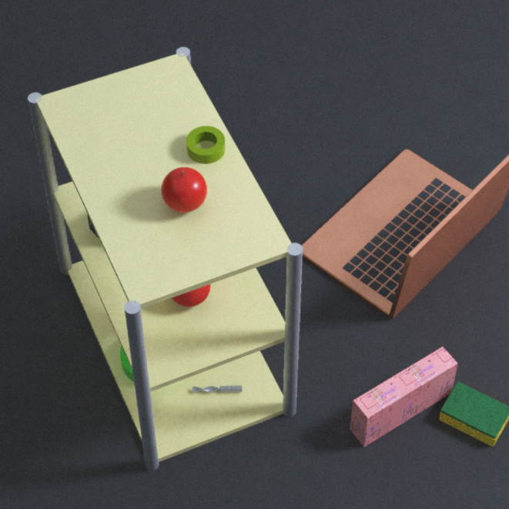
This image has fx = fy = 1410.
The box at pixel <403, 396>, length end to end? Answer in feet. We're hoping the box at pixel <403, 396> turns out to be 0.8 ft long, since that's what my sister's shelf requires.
Approximately 0.6 ft.

